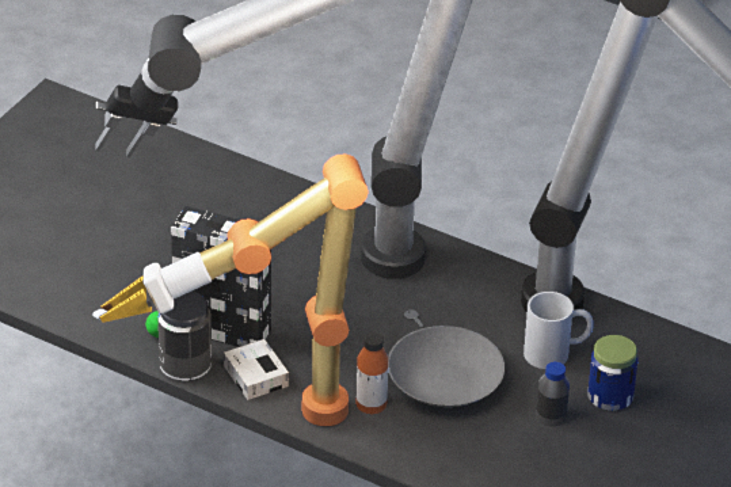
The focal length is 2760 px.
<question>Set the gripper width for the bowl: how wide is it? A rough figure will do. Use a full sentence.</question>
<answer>Measured across, the bowl comes to 0.2 meters.</answer>
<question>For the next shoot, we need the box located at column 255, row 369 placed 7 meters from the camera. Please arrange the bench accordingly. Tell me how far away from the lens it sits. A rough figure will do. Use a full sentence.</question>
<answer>The camera sees the box located at column 255, row 369 at a depth of 4.3 meters.</answer>
